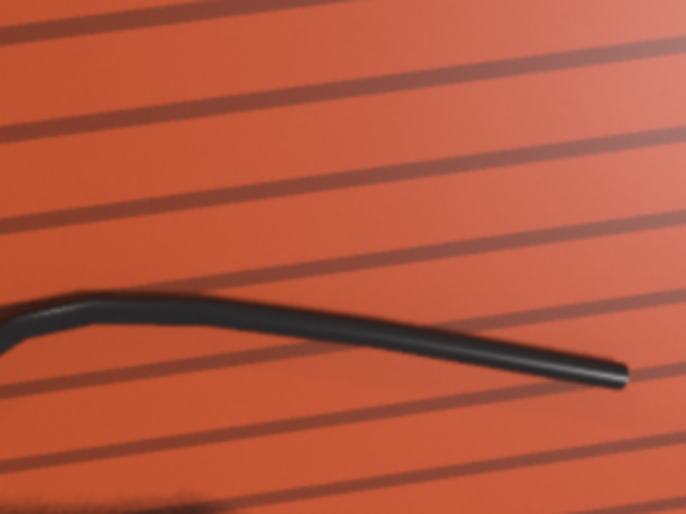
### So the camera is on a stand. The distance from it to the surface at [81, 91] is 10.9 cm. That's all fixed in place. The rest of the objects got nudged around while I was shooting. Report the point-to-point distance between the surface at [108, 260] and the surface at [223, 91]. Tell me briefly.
Straight line: 2.2 cm.

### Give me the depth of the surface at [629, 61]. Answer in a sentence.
The depth is 11.7 cm.

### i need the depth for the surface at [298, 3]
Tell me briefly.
11 cm from the camera.

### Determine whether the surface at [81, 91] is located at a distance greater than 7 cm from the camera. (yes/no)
Yes.

